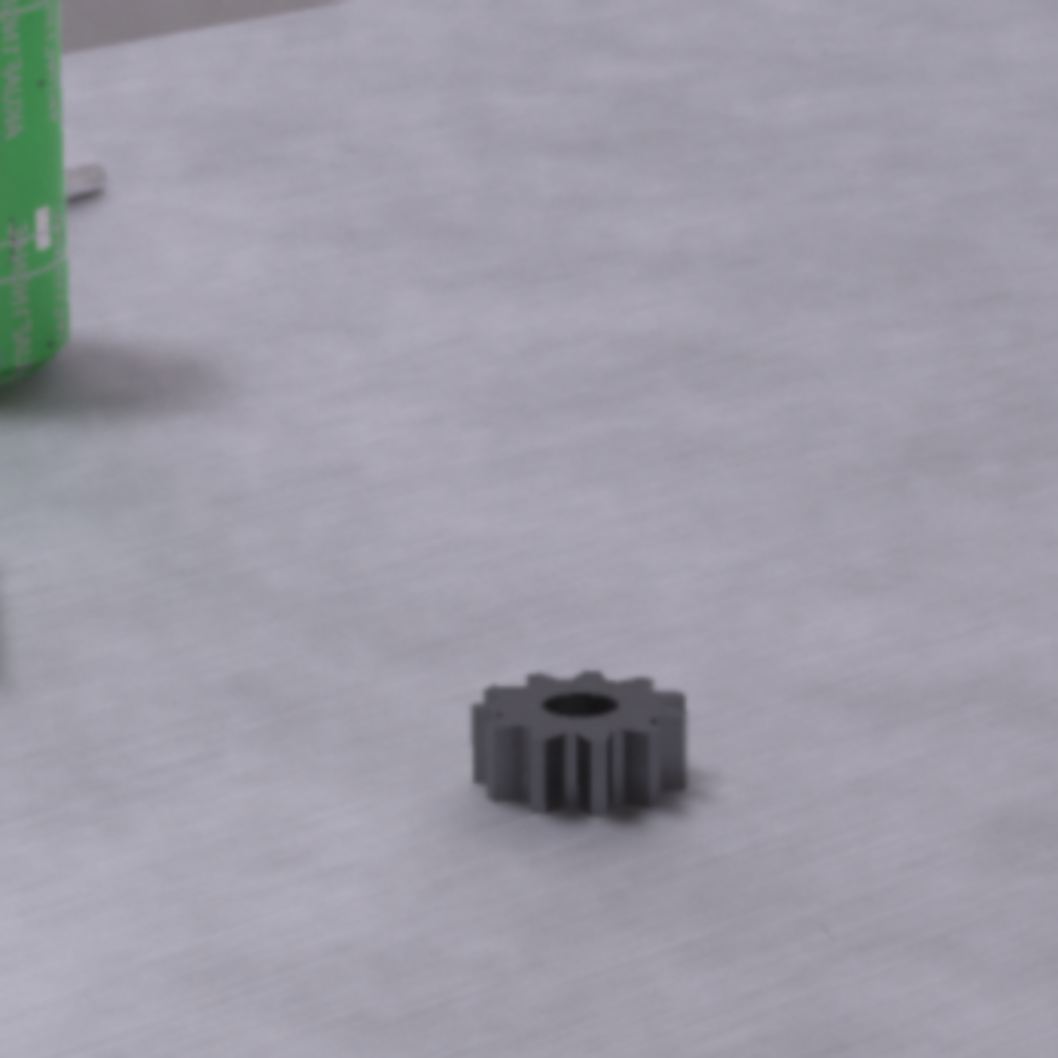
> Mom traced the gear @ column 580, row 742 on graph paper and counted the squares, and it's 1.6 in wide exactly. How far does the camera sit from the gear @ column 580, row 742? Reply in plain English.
That's 41.2 in.
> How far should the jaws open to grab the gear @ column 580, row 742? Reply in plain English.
It's 1.6 in.
